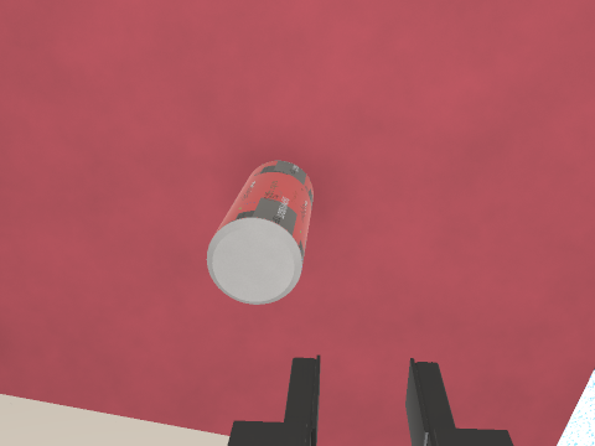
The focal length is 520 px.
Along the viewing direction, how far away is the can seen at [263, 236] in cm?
The can seen at [263, 236] sits about 27.8 cm away.
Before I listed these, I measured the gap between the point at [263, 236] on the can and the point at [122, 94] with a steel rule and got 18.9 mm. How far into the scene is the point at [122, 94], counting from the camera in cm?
Roughly 39.3 cm.
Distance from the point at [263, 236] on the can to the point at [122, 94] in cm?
It looks closer to 18.9 cm, so I'd double-check that 18.9 mm.
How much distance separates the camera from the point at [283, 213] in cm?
Looks like 29.8 cm.
